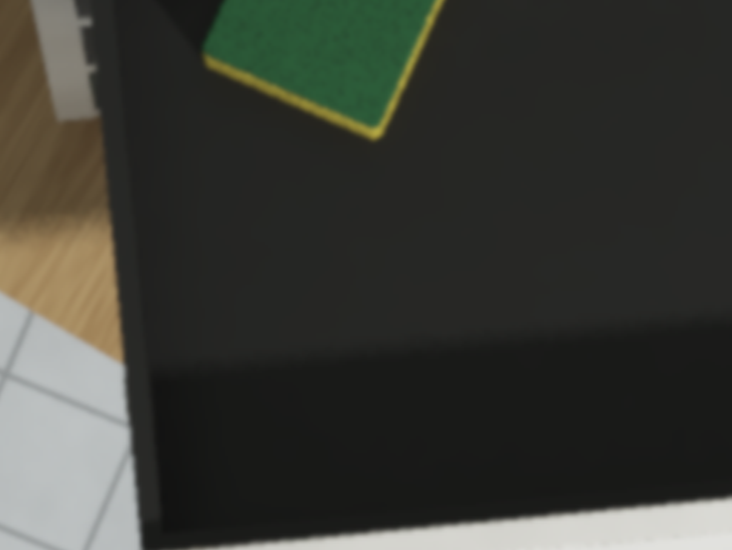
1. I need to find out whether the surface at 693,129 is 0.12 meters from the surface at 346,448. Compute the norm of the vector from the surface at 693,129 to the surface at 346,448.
About 0.16 meters
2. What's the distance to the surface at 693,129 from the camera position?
About 3.81 meters
